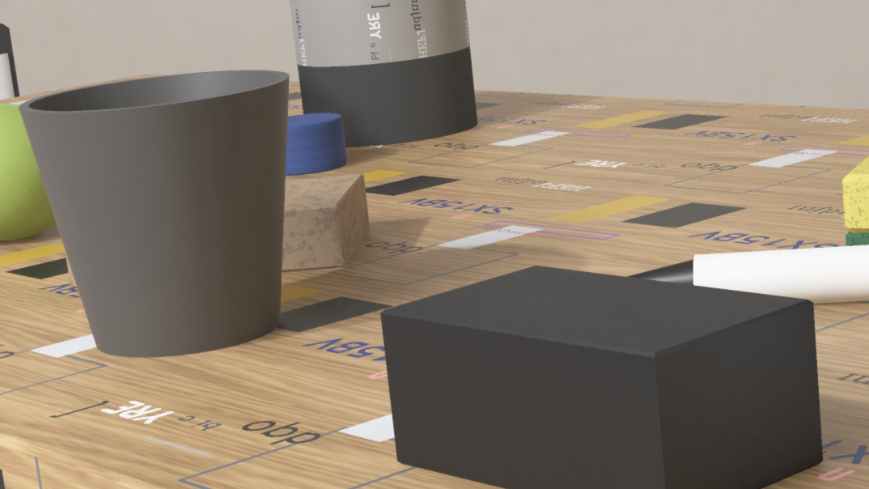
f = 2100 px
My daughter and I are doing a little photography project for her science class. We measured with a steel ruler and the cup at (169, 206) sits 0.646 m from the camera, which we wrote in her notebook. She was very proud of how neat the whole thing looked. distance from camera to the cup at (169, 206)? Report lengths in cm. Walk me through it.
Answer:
Distance from the camera ~ 64.6 cm (as stated)
So the depth is 64.6 cm.
